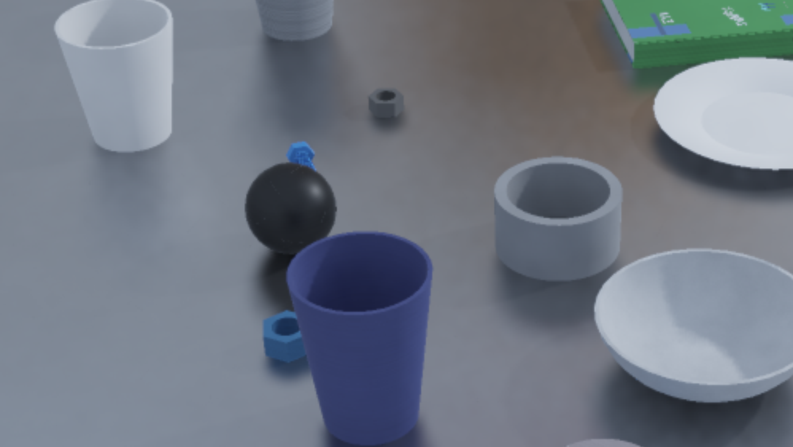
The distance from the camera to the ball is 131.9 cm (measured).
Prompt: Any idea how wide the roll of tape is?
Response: Approximately 10.2 cm.

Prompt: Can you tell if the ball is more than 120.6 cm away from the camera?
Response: Yep.

